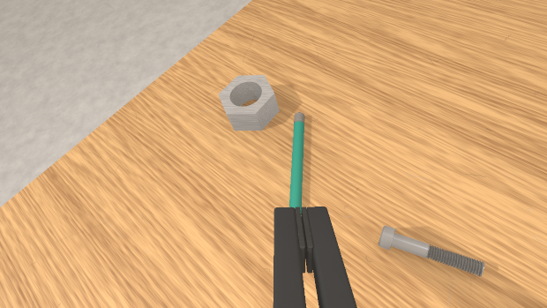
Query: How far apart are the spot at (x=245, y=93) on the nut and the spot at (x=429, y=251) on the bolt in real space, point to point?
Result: 172 millimetres.
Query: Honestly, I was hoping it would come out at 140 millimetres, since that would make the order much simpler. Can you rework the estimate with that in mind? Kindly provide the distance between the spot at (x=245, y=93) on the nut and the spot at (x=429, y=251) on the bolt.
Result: 172 millimetres.
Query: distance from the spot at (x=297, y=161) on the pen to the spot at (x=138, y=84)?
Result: 1490 millimetres.
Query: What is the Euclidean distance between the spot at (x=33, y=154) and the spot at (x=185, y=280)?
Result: 1547 millimetres.
